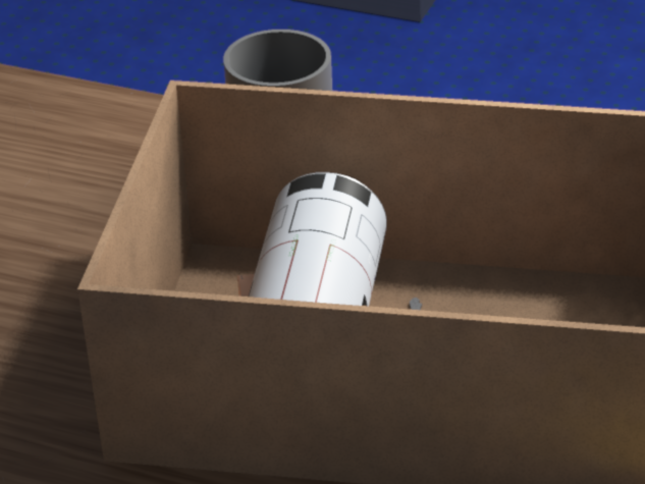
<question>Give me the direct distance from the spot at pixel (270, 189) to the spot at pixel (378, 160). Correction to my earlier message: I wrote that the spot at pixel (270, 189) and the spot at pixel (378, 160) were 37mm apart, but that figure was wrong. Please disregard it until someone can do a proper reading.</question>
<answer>The distance from the spot at pixel (270, 189) to the spot at pixel (378, 160) is 72mm.</answer>
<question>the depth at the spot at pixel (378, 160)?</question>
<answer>The depth of the spot at pixel (378, 160) is 1119mm.</answer>
